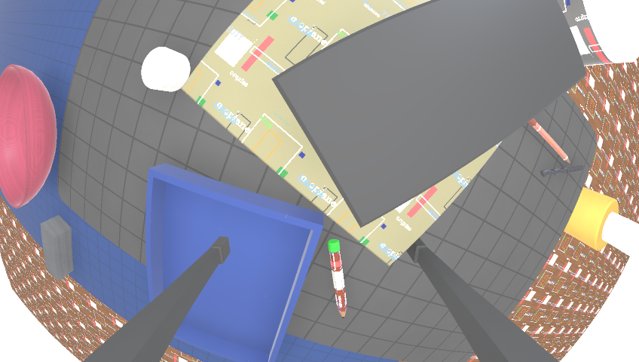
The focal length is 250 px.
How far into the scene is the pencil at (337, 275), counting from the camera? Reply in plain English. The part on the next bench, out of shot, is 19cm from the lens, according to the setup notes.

Relative to the camera, the pencil at (337, 275) sits at a depth of 21.9cm.

